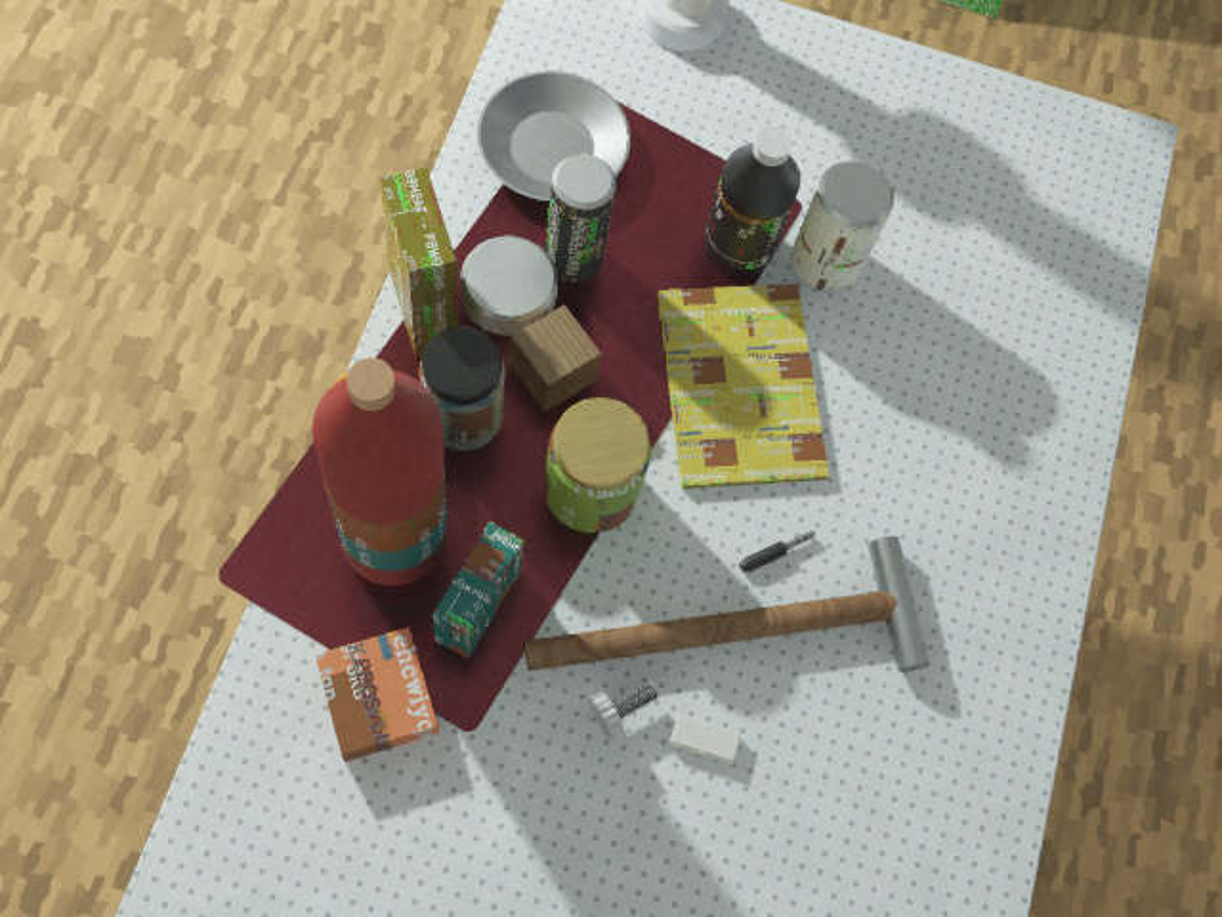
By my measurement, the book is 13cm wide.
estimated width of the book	13cm
